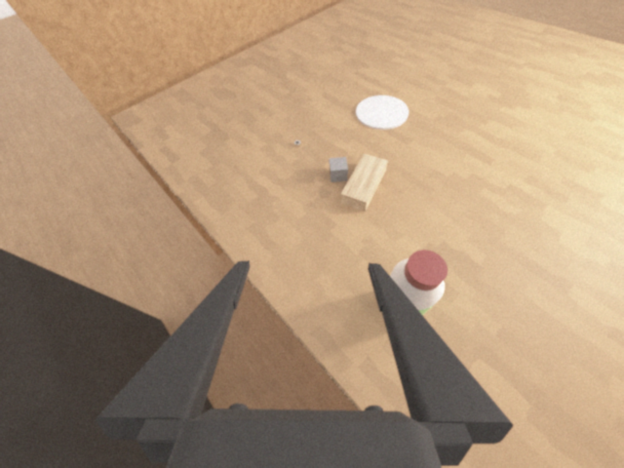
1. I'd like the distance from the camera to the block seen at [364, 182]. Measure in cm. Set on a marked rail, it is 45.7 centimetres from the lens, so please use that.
45.7 centimetres
